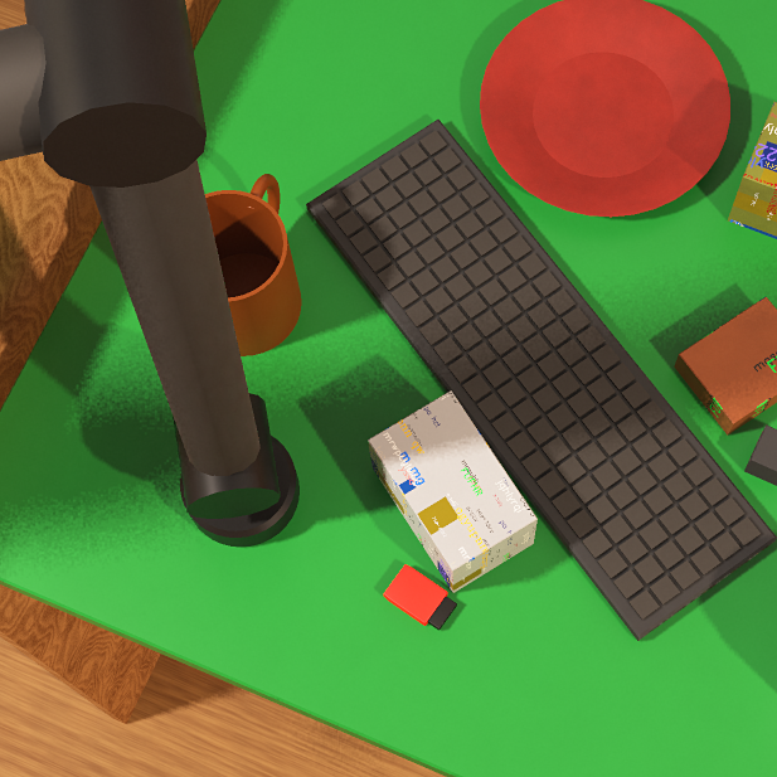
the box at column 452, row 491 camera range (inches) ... 45.2
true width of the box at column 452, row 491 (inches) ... 3.1
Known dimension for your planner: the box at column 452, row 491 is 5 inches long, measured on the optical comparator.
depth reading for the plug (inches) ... 46.3
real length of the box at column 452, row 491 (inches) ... 5
